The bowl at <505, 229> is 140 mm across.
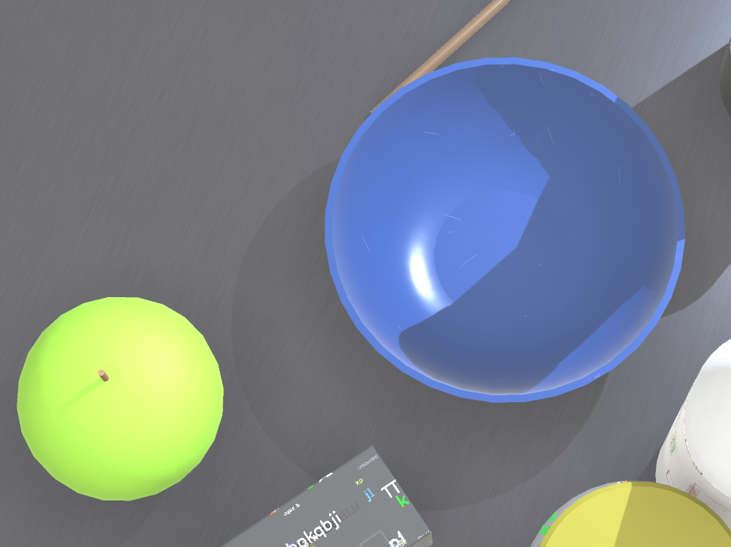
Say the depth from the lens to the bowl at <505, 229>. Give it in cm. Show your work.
Physical size ≈ 14.0 cm, as given
Opposite edges: (325, 229), (684, 229)
Size in the image = 684 - 325 = 359 px
Focal length ≈ 2090 px
Depth = focal length × physical size / size in the image = 2090 × 14.0 / 359 = 81.5 cm
